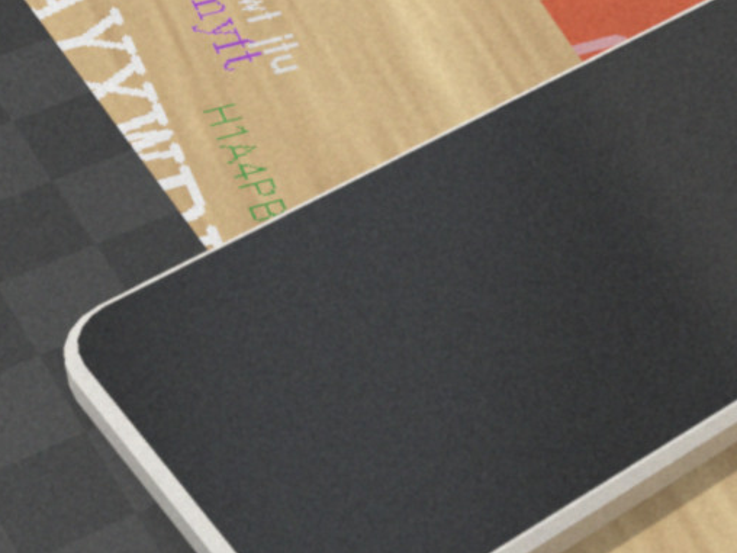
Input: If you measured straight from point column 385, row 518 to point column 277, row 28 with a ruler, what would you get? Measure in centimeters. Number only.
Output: 11.4
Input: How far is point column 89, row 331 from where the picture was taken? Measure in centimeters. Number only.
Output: 28.3
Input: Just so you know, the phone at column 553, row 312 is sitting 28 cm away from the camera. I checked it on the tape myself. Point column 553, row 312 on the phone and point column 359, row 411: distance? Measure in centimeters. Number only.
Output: 3.3
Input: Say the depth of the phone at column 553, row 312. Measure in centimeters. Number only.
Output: 28
